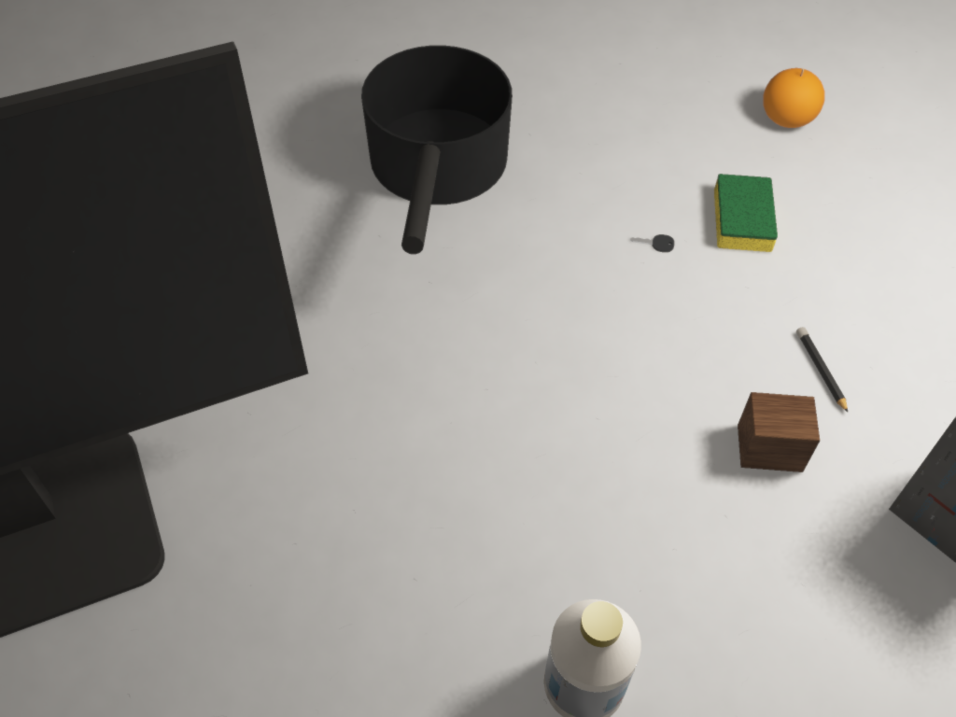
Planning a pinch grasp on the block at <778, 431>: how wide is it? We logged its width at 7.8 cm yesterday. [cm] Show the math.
True size = 7.8 cm, as given
Answer: 7.8 cm
